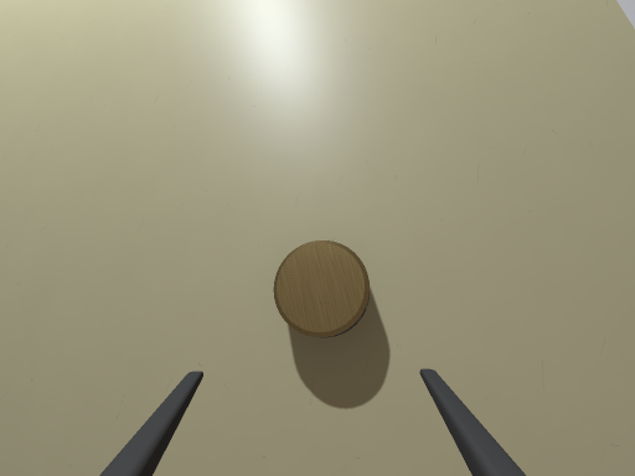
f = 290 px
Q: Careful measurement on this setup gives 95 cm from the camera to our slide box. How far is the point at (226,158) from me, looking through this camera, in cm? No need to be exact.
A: 36 cm
